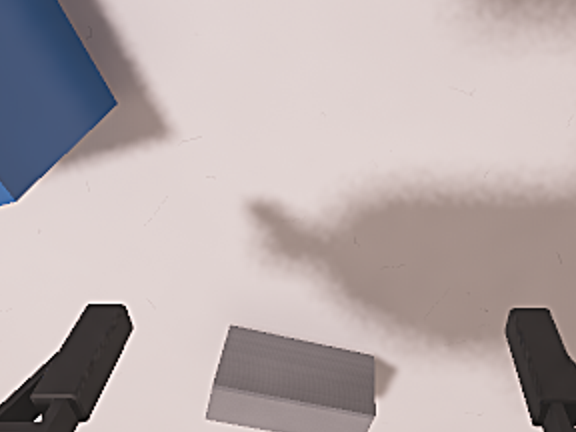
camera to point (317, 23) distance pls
The camera is 6.2 in from point (317, 23).
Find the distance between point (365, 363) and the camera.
9 in, roughly.
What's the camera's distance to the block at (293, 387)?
The camera is 8.3 in from the block at (293, 387).
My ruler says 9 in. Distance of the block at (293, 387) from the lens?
It's 9 in, as stated.
